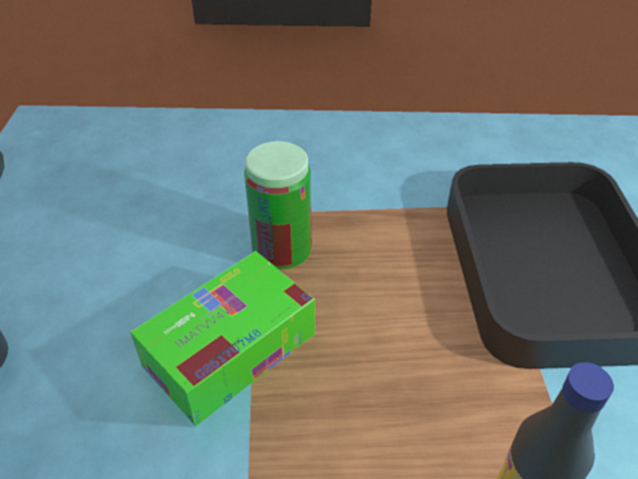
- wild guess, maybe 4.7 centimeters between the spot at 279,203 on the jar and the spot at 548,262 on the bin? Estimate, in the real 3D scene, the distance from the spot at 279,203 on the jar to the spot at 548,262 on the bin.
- 36.7 centimeters
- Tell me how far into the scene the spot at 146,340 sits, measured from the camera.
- 65.9 centimeters
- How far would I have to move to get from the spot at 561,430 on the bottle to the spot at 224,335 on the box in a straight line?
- 34.6 centimeters
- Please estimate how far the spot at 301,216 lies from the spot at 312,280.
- 9.4 centimeters
